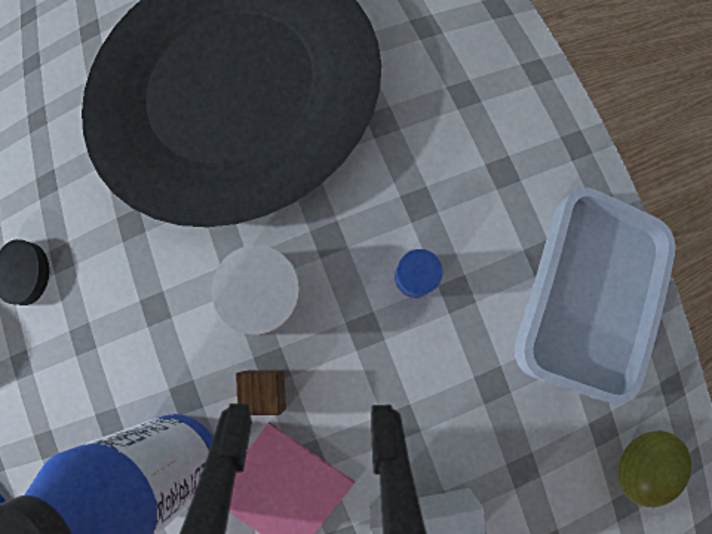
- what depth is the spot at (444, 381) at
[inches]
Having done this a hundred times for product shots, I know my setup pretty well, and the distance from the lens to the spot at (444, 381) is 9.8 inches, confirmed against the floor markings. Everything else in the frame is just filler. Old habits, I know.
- 9.8 inches
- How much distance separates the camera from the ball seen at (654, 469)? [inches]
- ~8 inches
